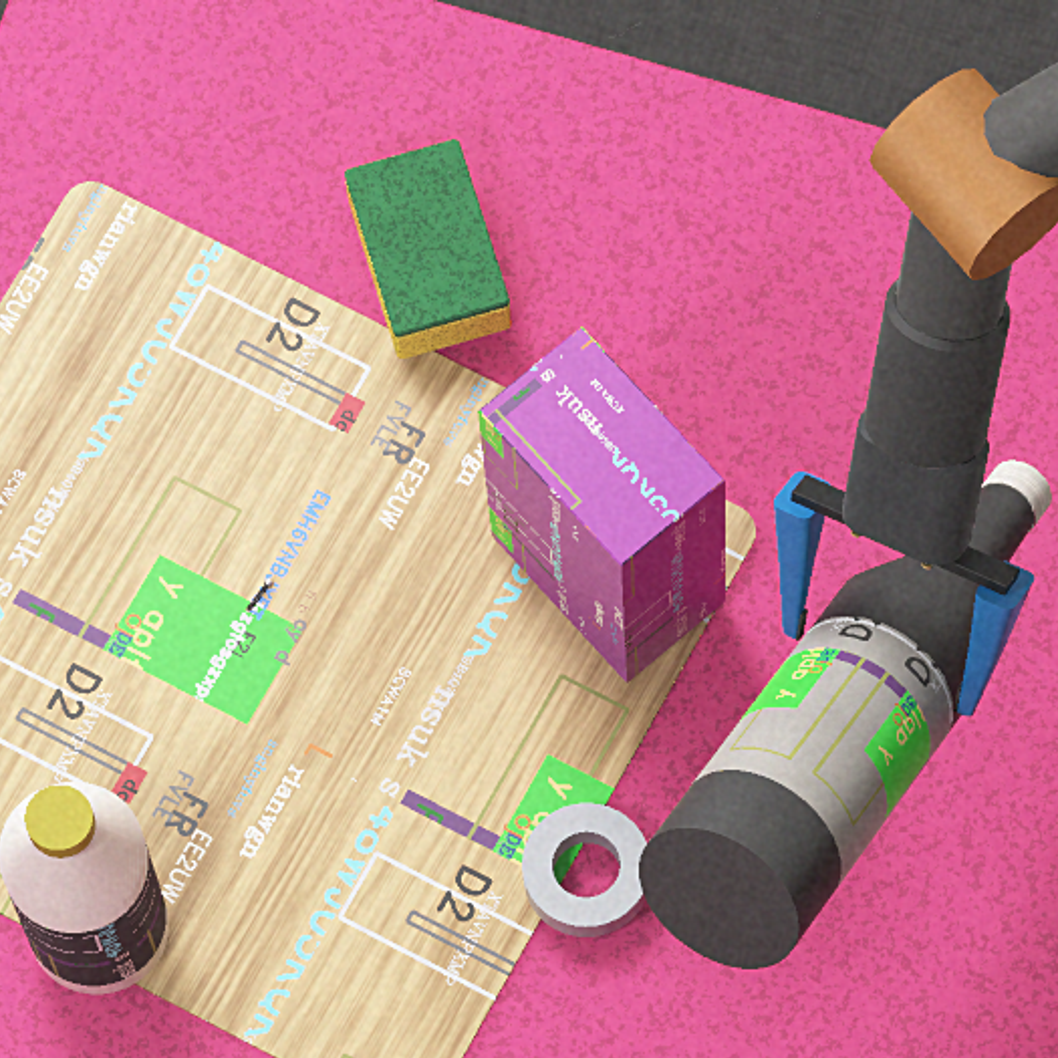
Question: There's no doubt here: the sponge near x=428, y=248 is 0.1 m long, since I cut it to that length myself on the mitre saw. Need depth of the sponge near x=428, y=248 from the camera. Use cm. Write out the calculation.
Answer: True span ≈ 10.0 cm (given)
Edge pixels: (399, 154), (457, 341)
Span in the image = √((457 − 399)² + (341 − 154)²) = 196 px
Focal length ≈ 6130 px
Depth = focal length × true span ÷ span in the image = 6130 × 10.0 ÷ 196 = 312.8 cm
